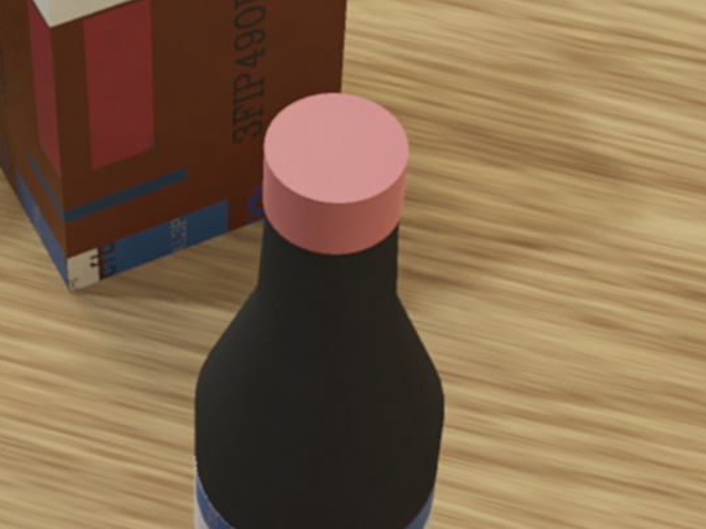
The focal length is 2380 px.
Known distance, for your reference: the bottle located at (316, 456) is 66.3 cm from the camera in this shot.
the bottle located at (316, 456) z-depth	66.3 cm.
